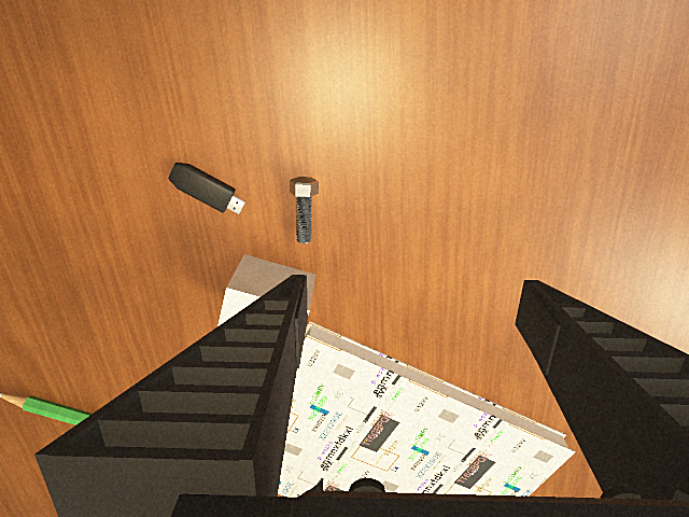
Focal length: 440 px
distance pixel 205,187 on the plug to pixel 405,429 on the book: 18 centimetres
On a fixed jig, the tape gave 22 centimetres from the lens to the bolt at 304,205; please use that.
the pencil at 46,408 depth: 29 centimetres
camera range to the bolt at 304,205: 22 centimetres
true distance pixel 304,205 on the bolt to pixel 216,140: 5 centimetres
